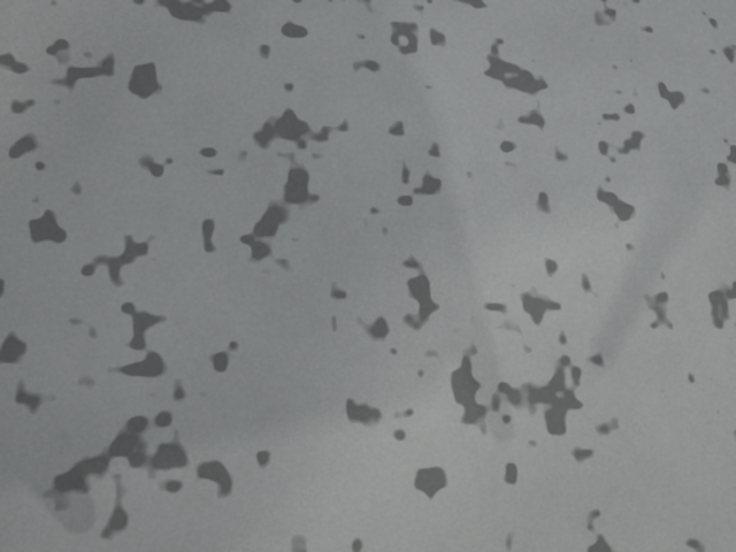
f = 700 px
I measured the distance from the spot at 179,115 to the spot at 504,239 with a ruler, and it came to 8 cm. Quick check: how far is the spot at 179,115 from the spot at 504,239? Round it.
8 cm.
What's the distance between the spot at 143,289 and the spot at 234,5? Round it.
About 7 cm.
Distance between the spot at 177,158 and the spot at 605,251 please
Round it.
About 10 cm.
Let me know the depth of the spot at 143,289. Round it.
About 15 cm.
